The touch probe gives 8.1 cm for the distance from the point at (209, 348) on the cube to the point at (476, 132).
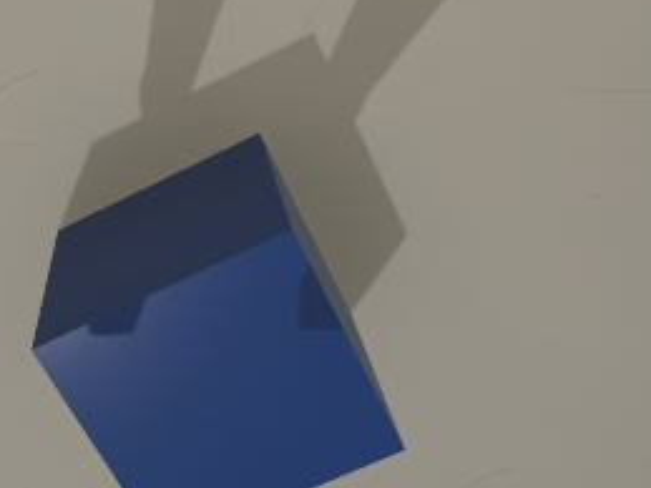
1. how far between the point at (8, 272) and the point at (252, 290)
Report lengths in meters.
0.074 meters
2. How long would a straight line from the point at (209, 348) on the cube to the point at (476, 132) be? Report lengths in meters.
0.081 meters
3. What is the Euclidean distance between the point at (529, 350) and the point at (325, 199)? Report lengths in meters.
0.064 meters
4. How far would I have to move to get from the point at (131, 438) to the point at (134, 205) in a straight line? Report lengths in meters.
0.051 meters
